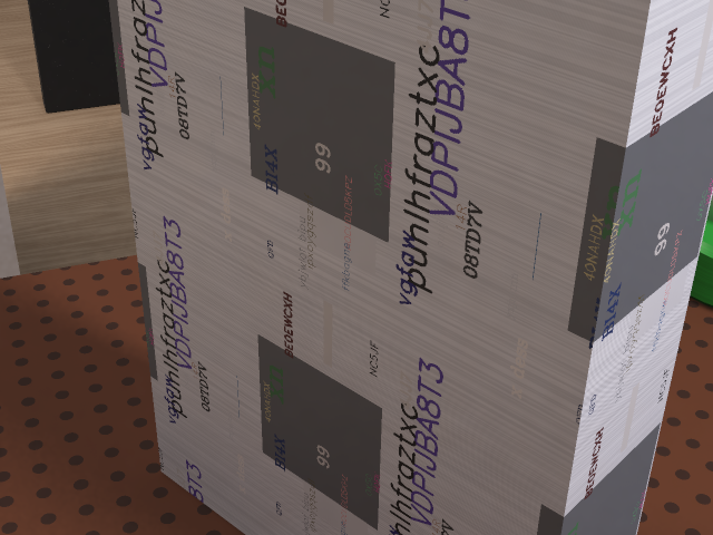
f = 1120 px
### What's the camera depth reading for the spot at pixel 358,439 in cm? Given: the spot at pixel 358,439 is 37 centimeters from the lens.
Depth: 37 centimeters.

